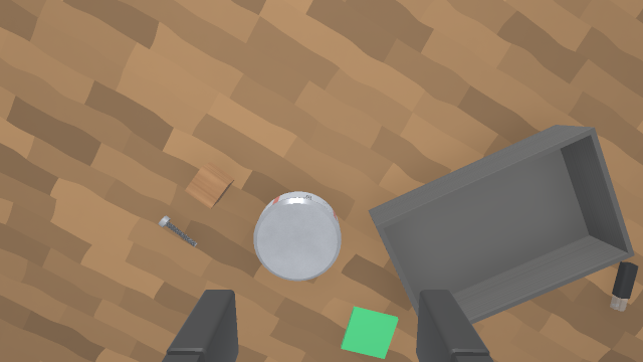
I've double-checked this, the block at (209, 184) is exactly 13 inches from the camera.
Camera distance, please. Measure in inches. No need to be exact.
13 inches
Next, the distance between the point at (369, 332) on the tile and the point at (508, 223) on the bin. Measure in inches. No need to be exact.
7 inches
